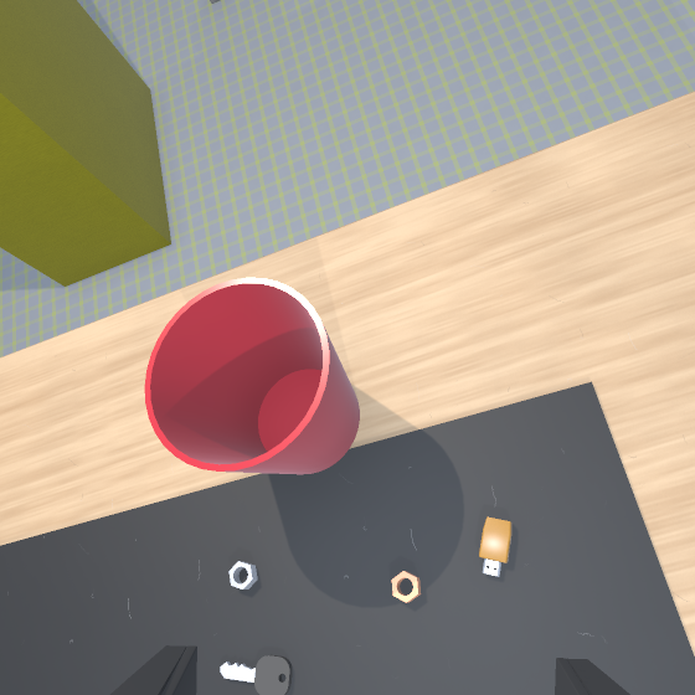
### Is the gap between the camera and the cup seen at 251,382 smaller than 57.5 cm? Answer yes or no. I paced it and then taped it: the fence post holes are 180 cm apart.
yes

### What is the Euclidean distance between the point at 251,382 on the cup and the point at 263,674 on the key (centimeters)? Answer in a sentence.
As the crow flies, the point at 251,382 on the cup to the point at 263,674 on the key is 15.1 cm.

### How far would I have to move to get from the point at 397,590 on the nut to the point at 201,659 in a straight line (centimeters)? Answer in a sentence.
The Euclidean distance from the point at 397,590 on the nut to the point at 201,659 measures 11.4 cm.

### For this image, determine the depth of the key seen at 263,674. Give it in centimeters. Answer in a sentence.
The key seen at 263,674 sits 32.7 cm from the camera.

